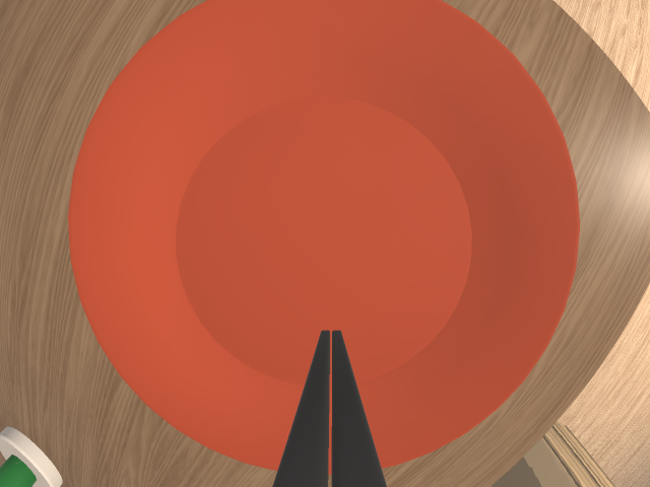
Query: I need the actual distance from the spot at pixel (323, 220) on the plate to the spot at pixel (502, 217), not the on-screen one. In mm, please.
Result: 84
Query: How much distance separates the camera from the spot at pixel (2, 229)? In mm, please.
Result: 146
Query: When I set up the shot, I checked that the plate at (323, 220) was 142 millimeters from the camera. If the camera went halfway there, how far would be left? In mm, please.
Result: 71
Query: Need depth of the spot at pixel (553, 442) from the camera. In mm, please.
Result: 817
